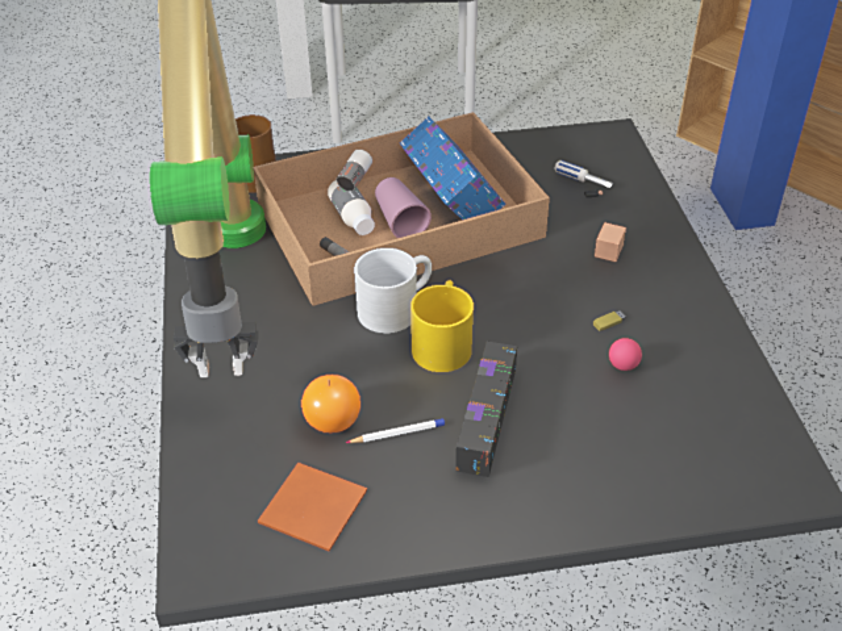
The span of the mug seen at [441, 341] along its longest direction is 0.12 meters.
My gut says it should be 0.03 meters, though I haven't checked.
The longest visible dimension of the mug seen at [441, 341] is 0.12 meters.
